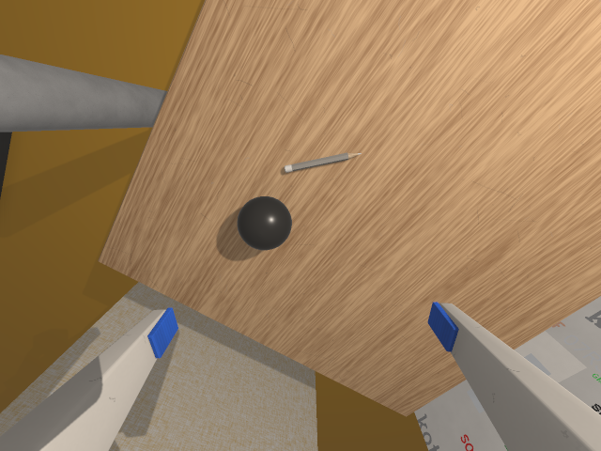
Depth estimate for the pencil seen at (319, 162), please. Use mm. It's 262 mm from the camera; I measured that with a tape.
The camera is 262 millimetres from the pencil seen at (319, 162).
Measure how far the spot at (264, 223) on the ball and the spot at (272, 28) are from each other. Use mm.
185 millimetres
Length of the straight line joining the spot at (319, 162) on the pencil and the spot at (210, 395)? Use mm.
I get 619 millimetres.
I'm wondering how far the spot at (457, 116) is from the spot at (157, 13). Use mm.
1219 millimetres
